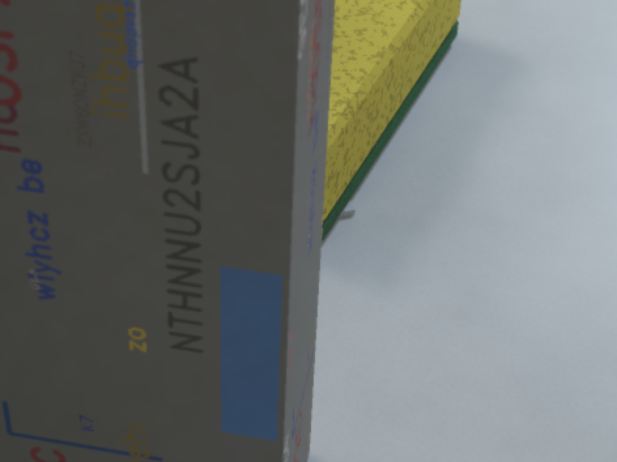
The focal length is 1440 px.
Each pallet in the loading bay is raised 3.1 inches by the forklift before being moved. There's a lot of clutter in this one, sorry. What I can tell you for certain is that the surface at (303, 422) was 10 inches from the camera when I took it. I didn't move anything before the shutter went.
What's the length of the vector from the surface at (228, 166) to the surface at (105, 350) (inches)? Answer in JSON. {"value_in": 1.7}
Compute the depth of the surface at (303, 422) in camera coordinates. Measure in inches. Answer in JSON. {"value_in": 10}
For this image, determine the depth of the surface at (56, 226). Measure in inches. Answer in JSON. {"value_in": 8}
